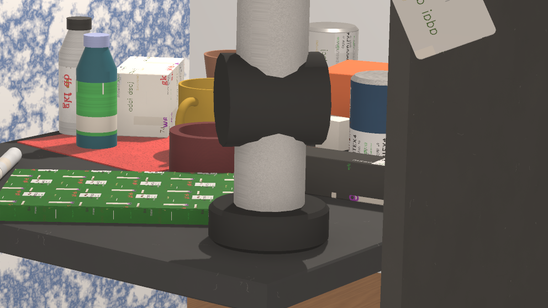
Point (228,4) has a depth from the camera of 4.84 m.
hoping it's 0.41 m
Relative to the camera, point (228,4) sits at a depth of 4.84 m.
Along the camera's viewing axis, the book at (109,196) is 1.74 m out.
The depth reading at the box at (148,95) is 2.08 m.
